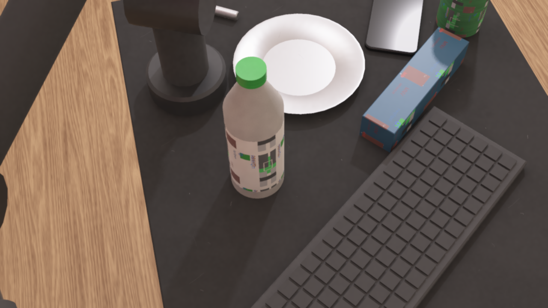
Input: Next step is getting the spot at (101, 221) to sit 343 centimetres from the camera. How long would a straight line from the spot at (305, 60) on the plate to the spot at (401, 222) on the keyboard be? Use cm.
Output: 27
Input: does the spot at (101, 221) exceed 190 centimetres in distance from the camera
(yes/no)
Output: No
